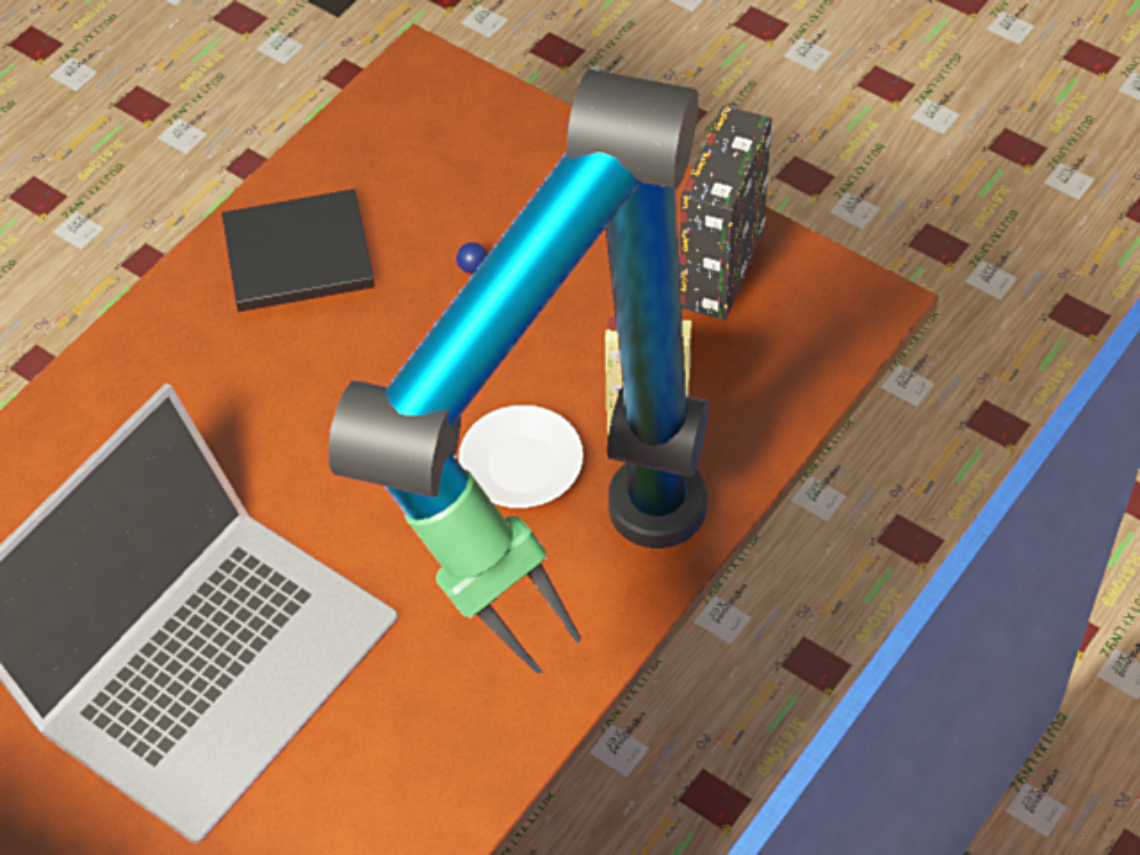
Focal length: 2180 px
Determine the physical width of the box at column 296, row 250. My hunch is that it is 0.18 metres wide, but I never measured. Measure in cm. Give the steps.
Depth ≈ 273.7 cm
Edge pixels: (230, 262), (363, 238)
Size in the image = sqrt((363 - 230)^2 + (262 - 238)^2) = 135 px
Actual size = depth * size in the image / focal length = 273.7 * 135 / 2180 = 16.9 cm
